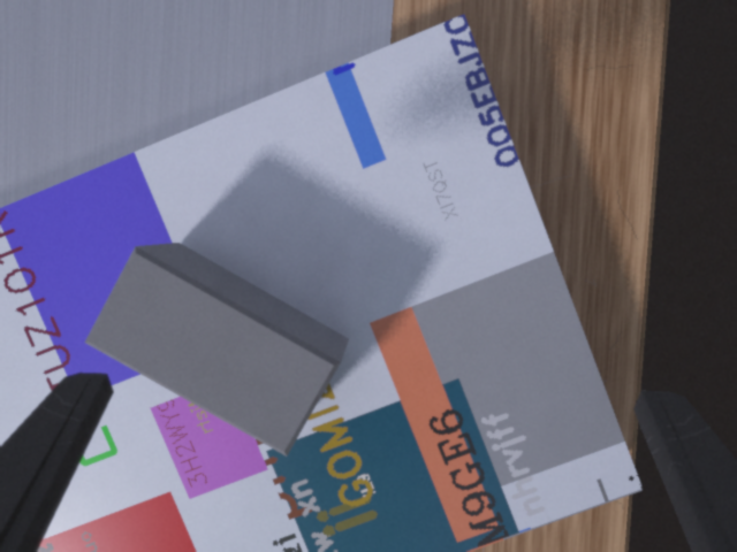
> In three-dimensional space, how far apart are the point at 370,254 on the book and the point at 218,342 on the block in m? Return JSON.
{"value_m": 0.046}
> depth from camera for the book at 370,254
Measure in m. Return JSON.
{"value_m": 0.153}
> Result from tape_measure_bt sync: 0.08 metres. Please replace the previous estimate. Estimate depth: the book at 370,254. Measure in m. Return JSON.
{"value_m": 0.08}
